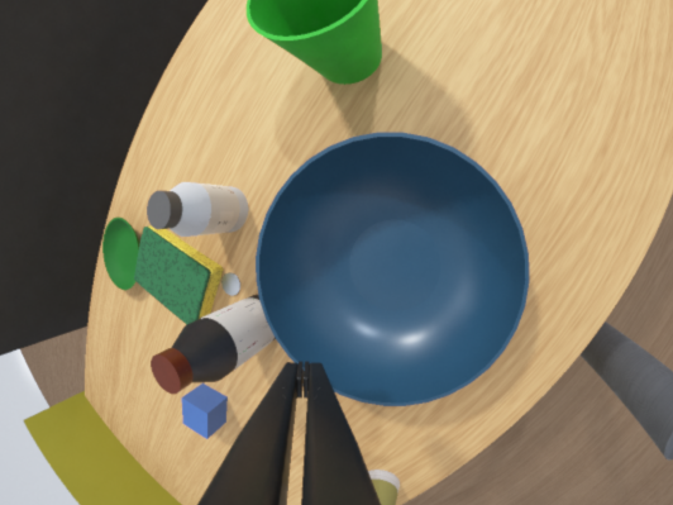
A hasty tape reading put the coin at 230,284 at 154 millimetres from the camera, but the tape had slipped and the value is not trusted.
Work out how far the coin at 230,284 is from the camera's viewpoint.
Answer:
In camera coordinates, the coin at 230,284 has a depth of 298 millimetres.
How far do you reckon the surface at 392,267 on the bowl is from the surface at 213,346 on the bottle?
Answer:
In the real scene, the surface at 392,267 on the bowl and the surface at 213,346 on the bottle are separated by 152 millimetres, point to point.
